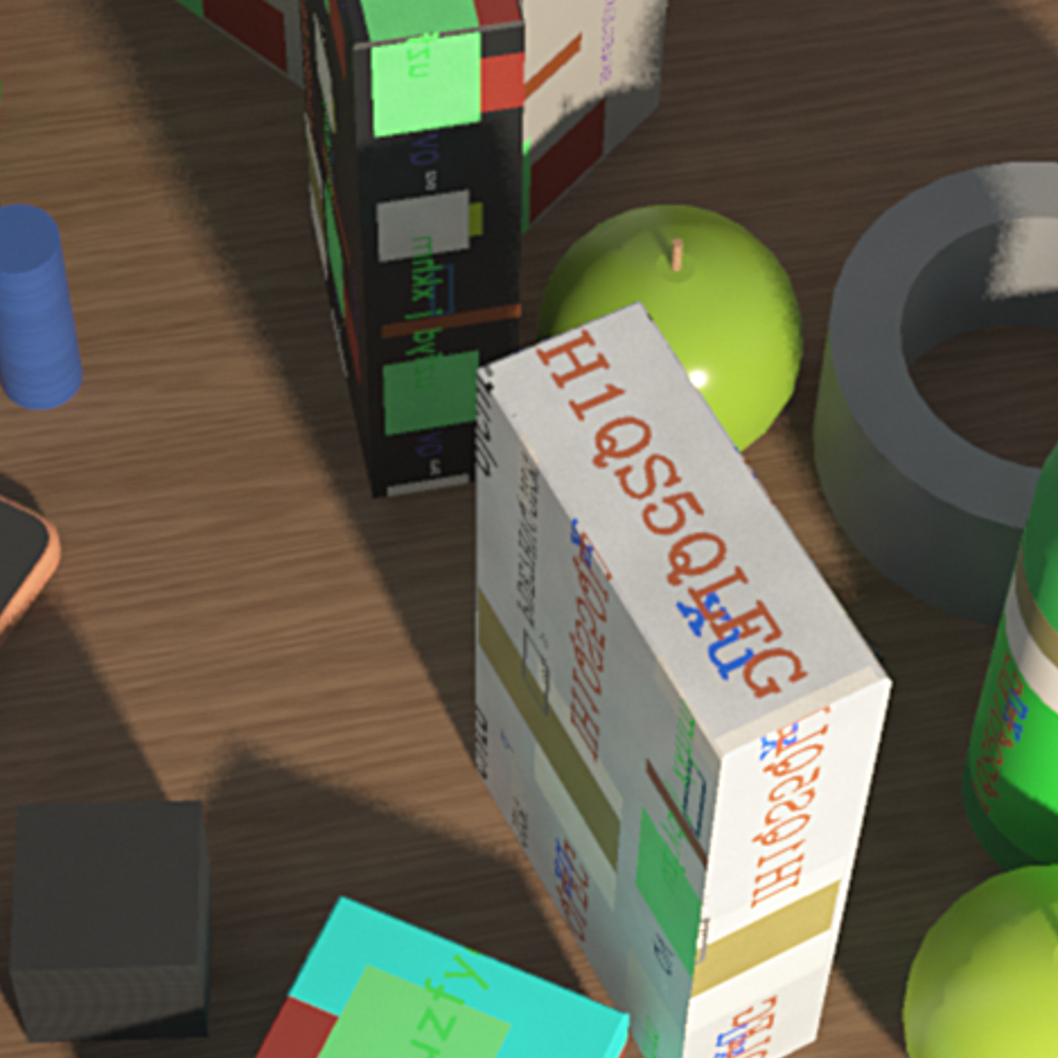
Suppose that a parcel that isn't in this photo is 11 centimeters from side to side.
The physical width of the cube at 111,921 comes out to 4 centimeters.
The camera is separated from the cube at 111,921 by 77 centimeters.
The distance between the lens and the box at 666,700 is 67 centimeters.
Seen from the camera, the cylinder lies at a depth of 85 centimeters.
